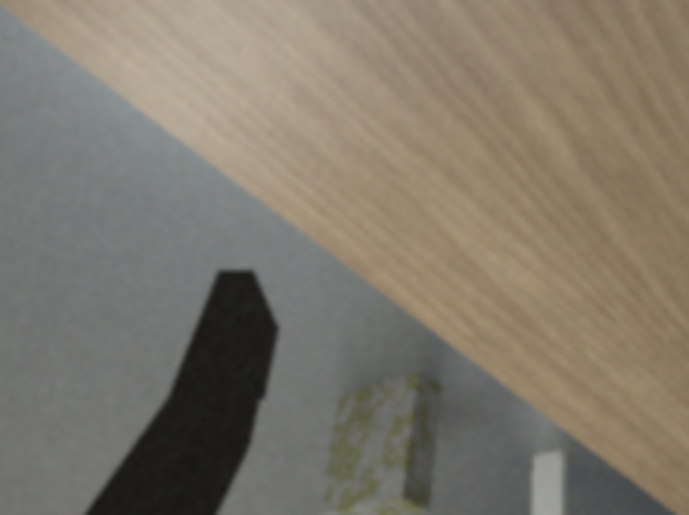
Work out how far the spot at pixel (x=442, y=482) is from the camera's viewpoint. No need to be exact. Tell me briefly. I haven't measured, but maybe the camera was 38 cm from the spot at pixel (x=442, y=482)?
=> The spot at pixel (x=442, y=482) has a depth from the camera of 266 cm.
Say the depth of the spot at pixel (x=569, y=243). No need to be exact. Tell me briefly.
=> The distance from the camera to the spot at pixel (x=569, y=243) is 54 cm.
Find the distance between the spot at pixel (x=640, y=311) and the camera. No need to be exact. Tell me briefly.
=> Along the camera's viewing axis, the spot at pixel (x=640, y=311) is 60 cm out.
